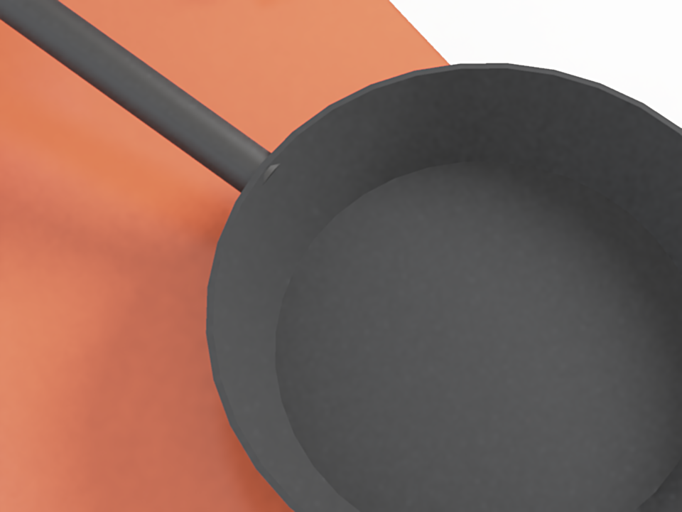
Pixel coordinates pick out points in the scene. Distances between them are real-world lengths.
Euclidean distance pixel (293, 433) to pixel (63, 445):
9.8 cm
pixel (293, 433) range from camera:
72.4 cm
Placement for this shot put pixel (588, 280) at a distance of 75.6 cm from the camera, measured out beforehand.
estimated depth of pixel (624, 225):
76.8 cm
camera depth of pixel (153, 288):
76 cm
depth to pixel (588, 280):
75.6 cm
